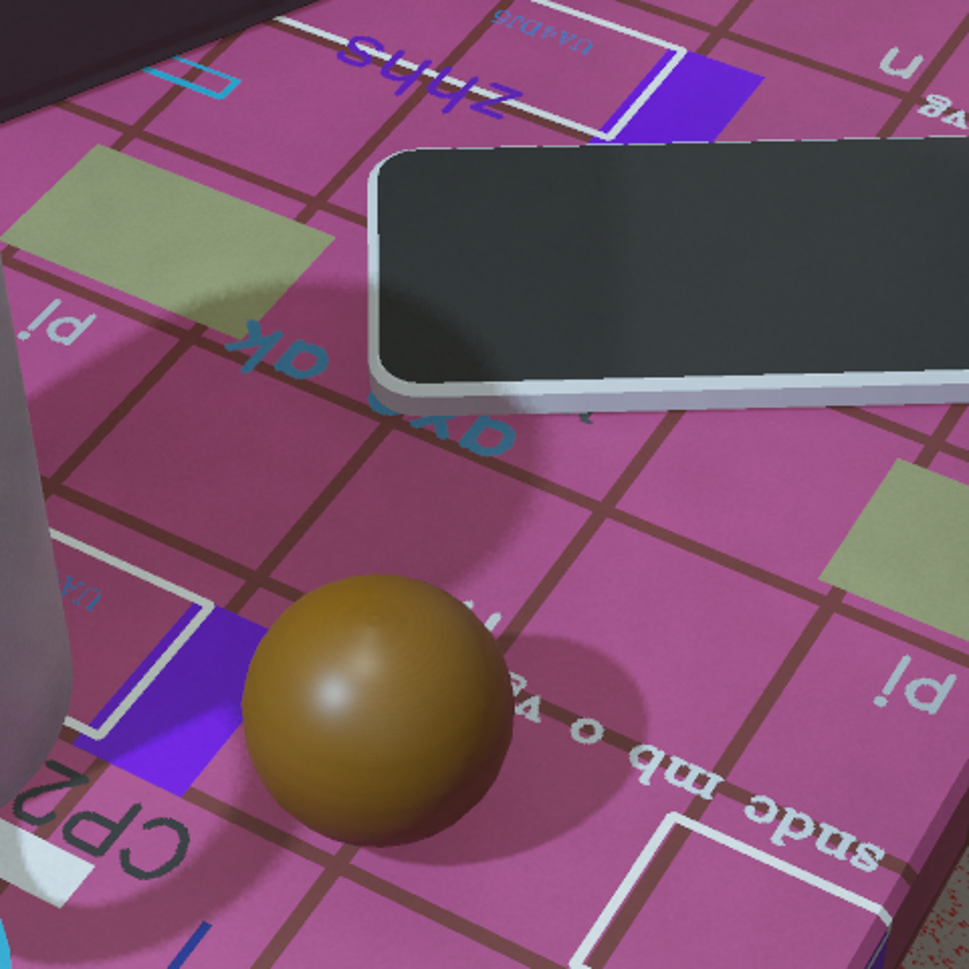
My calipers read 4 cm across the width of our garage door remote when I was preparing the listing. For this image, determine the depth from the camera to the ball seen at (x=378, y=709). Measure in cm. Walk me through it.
True span ~ 4.2 cm
Edges: (243, 710), (513, 710)
Span in pixels = 513 - 243 = 270 px
Focal length ~ 2770 px
Distance = focal length * true span / span in pixels = 2770 * 4.2 / 270 = 43.1 cm
